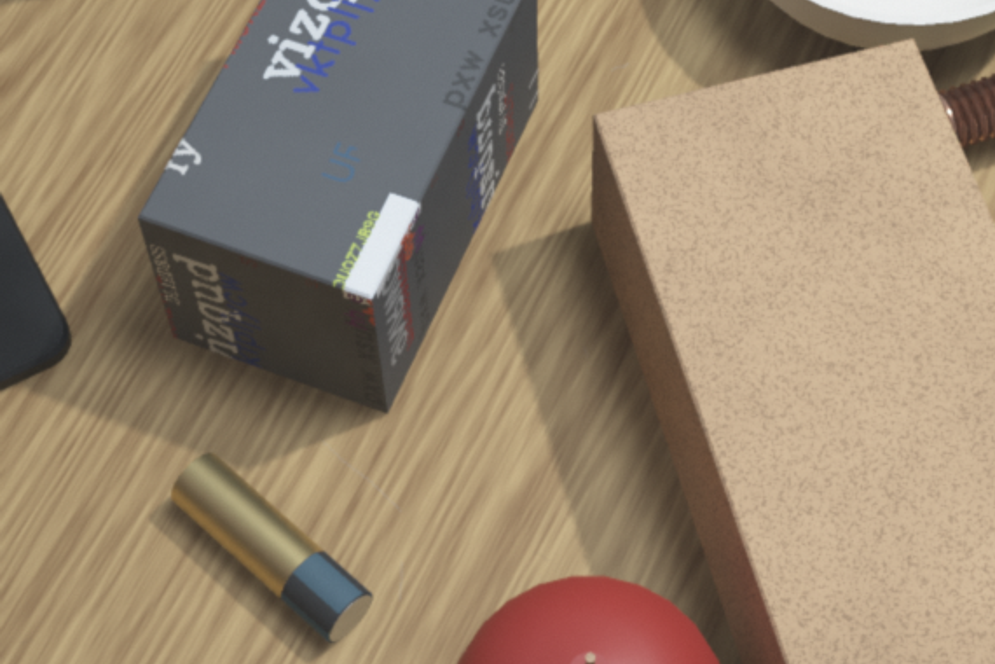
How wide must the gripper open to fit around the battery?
Measured across, the battery comes to 0.018m.
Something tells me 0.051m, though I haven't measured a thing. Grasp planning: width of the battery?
Edge to edge, the battery spans 0.018m.
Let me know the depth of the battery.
In camera coordinates, the battery has a depth of 0.661m.
